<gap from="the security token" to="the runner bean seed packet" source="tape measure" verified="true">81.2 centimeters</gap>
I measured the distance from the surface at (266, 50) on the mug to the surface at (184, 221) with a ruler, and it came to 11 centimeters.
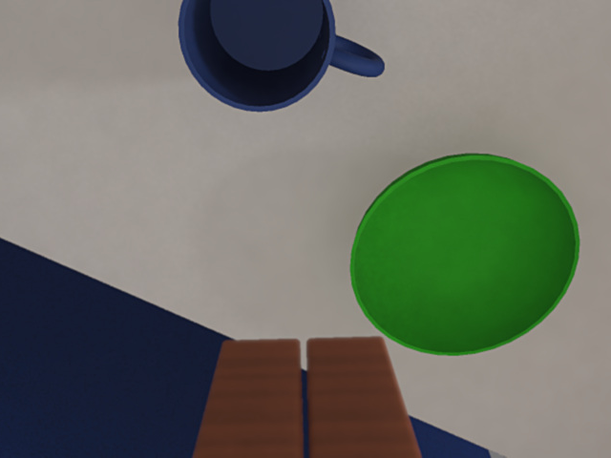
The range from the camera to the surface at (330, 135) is 32.6 centimeters.
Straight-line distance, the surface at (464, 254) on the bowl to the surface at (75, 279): 55.4 centimeters.
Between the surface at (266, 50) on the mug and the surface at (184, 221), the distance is 11 centimeters.
